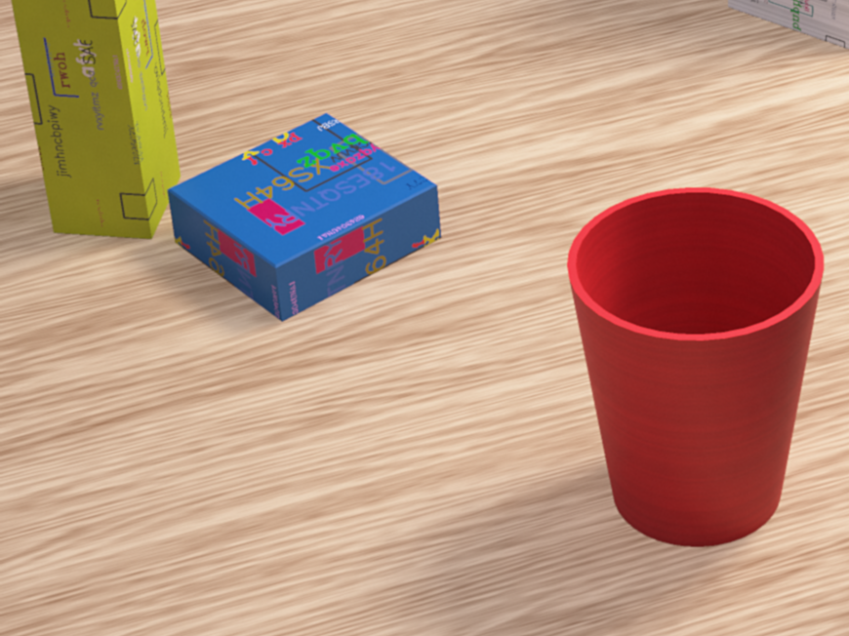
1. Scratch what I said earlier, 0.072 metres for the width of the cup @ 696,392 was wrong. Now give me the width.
0.076 metres.
